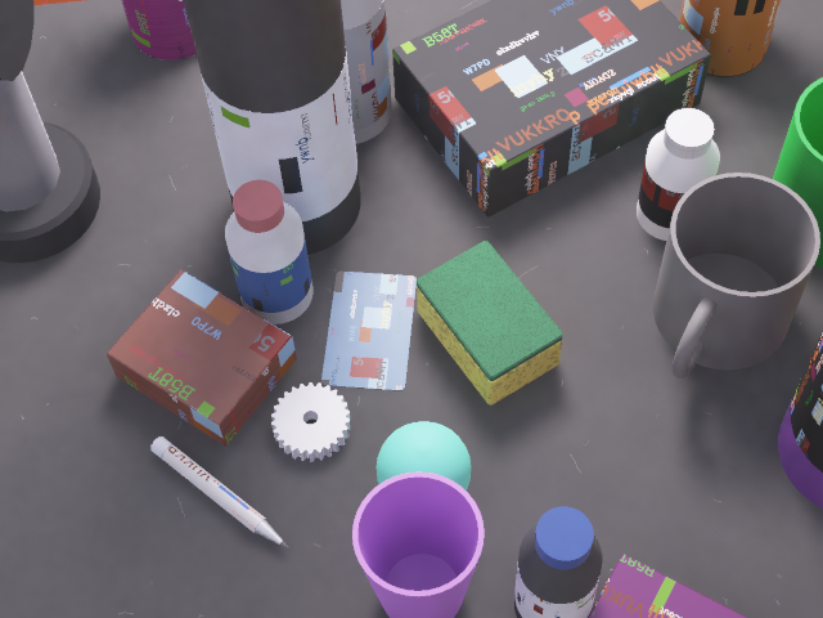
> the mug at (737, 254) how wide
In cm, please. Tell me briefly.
8.6cm, roughly.
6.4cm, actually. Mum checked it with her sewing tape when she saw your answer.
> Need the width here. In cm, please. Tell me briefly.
Based on your figure, 6.4cm.
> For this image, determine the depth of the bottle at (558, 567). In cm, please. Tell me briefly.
The depth is 56.1cm.
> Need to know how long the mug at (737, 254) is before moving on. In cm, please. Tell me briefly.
9.4cm.
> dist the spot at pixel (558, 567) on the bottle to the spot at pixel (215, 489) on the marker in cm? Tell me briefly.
17.5cm
